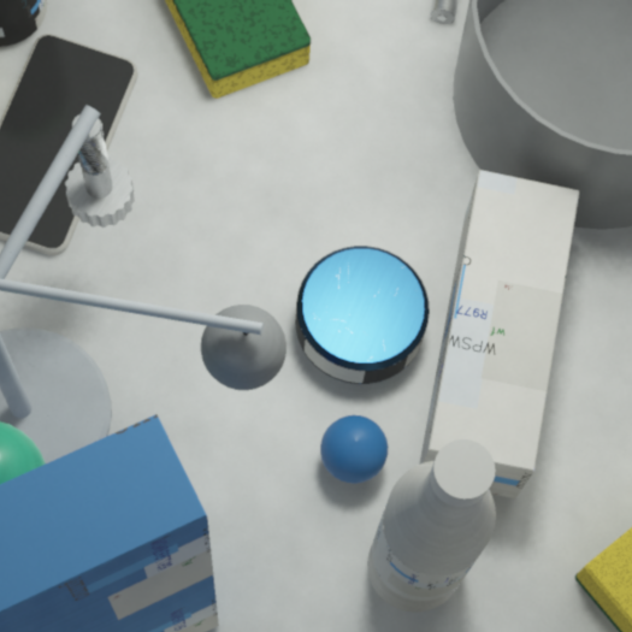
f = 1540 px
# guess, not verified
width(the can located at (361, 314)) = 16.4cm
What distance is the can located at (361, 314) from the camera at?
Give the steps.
True size ≈ 8.5 cm
Endpoints: (295, 314), (429, 314)
Apparent size = 429 - 295 = 134 px
Depth = focal length × true size / apparent size = 1540 × 8.5 / 134 = 97.7 cm
